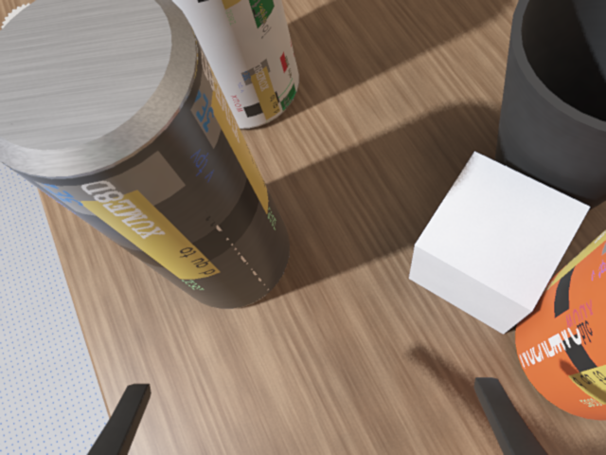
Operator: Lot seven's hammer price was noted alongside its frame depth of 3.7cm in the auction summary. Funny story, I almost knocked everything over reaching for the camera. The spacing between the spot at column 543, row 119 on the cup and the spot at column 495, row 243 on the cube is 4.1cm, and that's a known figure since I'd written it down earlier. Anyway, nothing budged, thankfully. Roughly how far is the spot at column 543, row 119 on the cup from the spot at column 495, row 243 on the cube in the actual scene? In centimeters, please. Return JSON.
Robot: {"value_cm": 4.1}
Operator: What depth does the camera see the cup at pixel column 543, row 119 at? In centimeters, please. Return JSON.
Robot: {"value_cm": 15.3}
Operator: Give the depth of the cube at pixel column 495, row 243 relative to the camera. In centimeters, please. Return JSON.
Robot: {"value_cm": 16.9}
